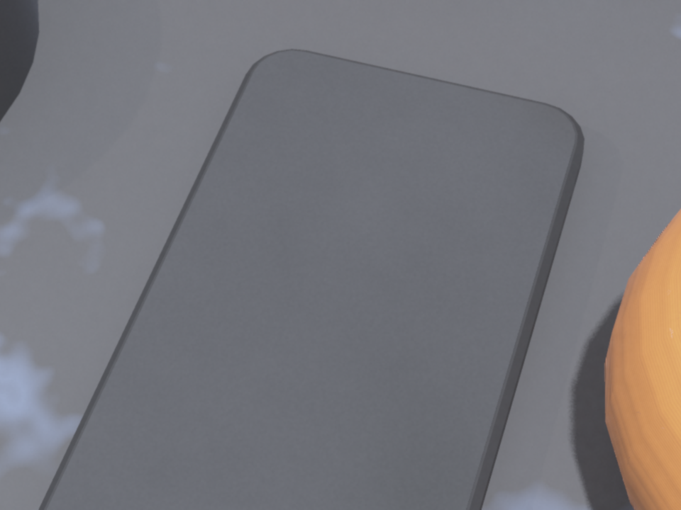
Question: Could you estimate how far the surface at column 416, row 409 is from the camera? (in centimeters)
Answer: Maybe 25 cm.

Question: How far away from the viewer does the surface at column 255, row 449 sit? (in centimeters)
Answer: 24.7 cm, roughly.

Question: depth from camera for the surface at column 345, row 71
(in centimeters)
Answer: 29.5 cm, roughly.

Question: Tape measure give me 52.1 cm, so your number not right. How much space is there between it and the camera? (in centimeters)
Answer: 52.1 cm, going by the figure you gave.

